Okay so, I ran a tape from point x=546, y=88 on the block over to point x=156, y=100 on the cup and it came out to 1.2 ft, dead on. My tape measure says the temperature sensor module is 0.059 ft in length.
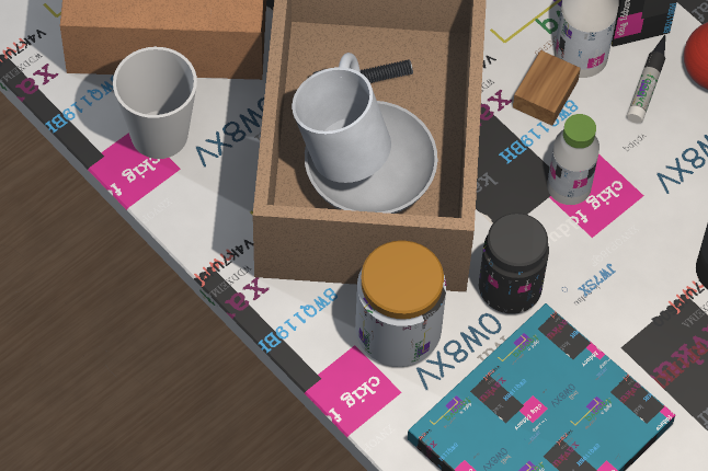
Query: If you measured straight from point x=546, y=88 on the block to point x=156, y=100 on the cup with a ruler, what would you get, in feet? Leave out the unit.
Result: 1.2
